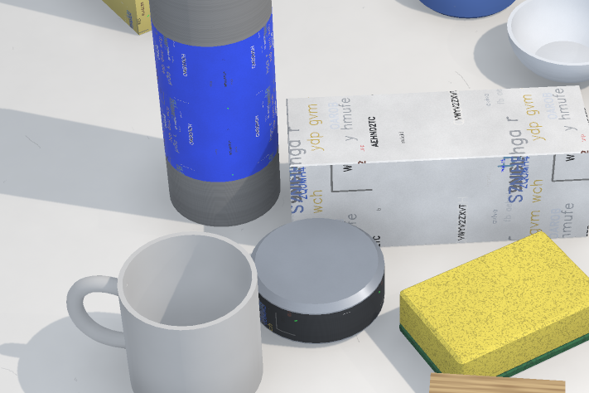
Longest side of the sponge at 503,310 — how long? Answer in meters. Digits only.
0.115
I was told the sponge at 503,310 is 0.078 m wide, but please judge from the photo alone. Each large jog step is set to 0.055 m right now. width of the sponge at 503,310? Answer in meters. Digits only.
0.077
